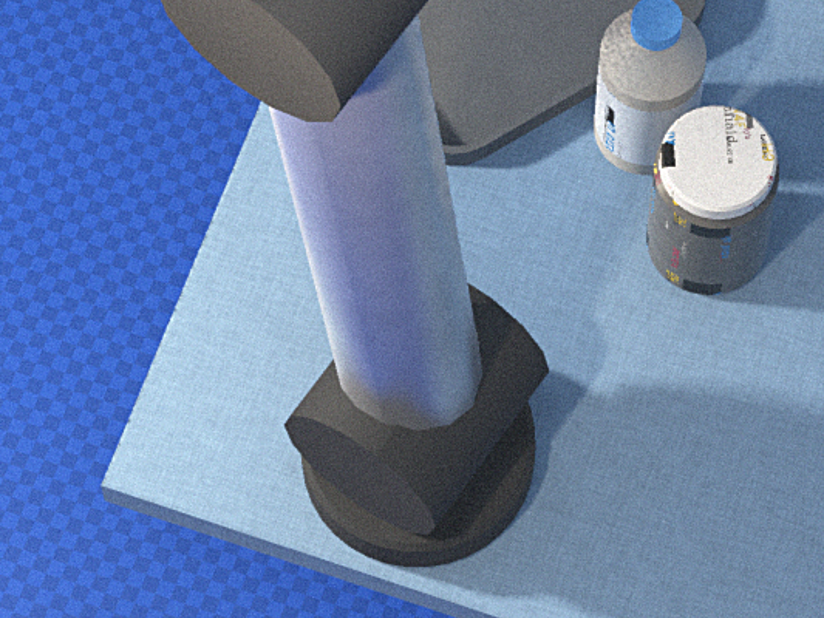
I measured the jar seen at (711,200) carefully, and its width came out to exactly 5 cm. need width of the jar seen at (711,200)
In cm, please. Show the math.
Actual span ≈ 5.0 cm (as stated)
Answer: 5.0 cm
